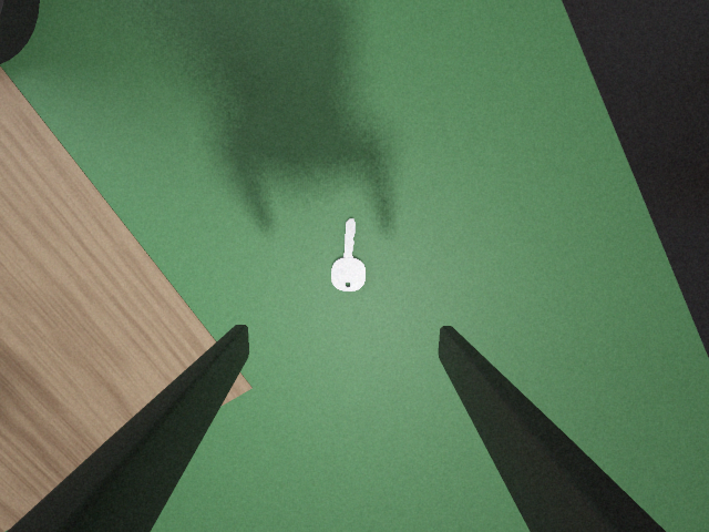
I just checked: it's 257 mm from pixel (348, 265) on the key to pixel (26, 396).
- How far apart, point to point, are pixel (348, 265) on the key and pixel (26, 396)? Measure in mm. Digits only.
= 257
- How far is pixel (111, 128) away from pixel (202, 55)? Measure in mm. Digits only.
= 71
